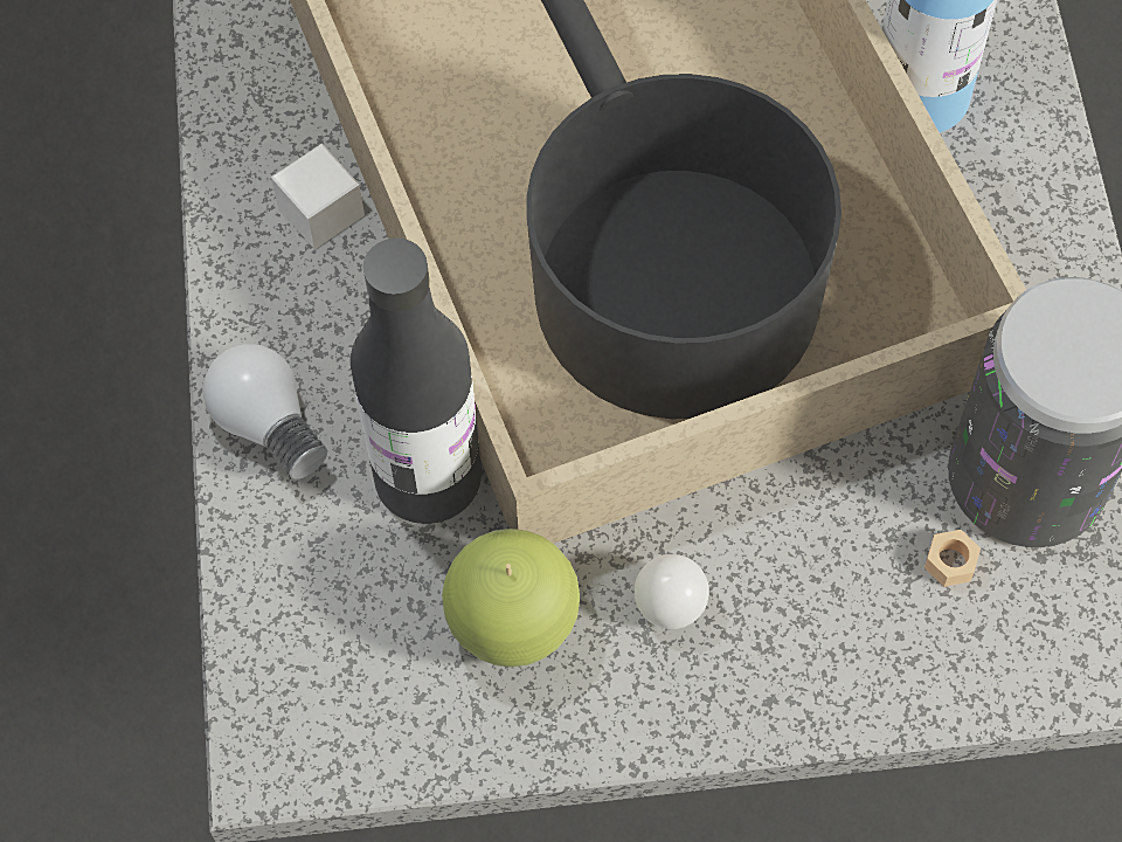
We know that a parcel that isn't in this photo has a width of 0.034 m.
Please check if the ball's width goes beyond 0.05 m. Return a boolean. False
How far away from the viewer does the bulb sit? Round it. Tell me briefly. Around 1.23 m.
